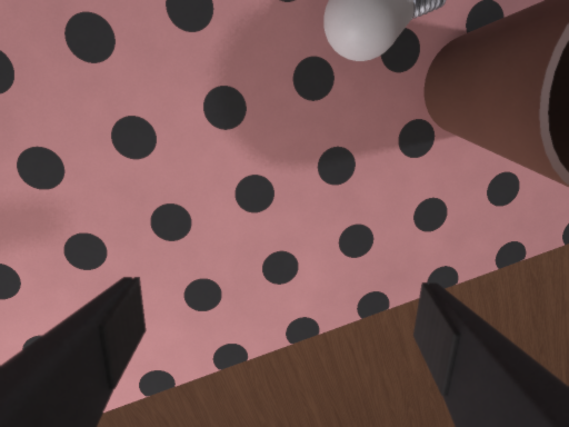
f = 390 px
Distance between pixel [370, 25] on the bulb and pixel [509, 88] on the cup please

6.3 cm

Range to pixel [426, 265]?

25.2 cm

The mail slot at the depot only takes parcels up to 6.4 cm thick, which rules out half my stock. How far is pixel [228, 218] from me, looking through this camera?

22.1 cm

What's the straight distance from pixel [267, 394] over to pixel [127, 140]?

123.8 cm

